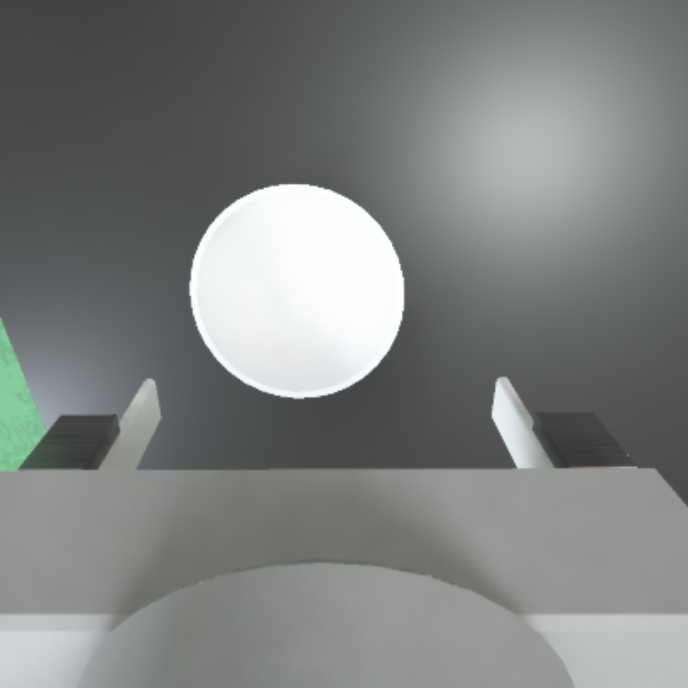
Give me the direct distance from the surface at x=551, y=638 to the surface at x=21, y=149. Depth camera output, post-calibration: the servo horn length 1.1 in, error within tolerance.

~11.7 in.

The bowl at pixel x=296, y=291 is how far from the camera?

~9.9 in.

